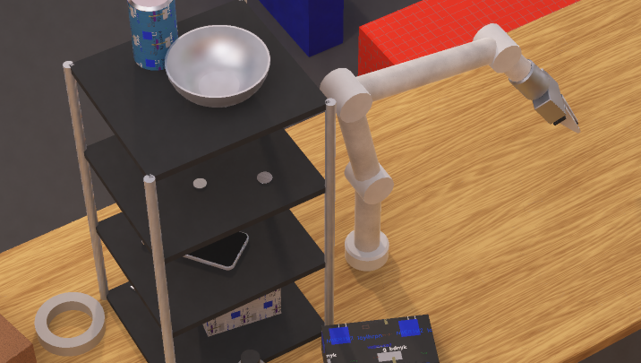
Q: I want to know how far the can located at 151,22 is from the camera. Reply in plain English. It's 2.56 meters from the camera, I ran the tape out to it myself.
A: The can located at 151,22 sits 2.56 meters from the camera.
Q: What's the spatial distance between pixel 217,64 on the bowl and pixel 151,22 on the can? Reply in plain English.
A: Measured in 3D, the distance from pixel 217,64 on the bowl to pixel 151,22 on the can is 0.14 meters.
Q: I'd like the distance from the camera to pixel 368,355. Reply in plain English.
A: The camera is separated from pixel 368,355 by 2.93 meters.
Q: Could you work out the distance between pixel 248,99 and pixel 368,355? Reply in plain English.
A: Taking depth into account, pixel 248,99 and pixel 368,355 are 0.59 meters apart.
